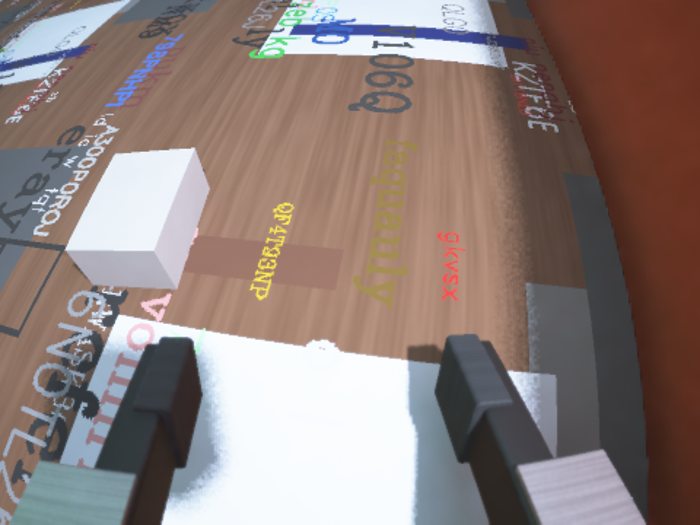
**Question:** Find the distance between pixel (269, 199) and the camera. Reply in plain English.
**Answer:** The depth is 18.1 cm.

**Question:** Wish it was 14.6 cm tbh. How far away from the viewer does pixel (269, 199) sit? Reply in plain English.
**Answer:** It's about 18.1 cm away.

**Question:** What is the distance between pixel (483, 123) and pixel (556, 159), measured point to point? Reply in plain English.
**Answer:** 4 cm

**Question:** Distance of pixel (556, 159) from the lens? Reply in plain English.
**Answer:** 19.1 cm or so.

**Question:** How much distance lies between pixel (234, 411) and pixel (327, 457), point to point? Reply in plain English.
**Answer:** 3.2 cm or so.

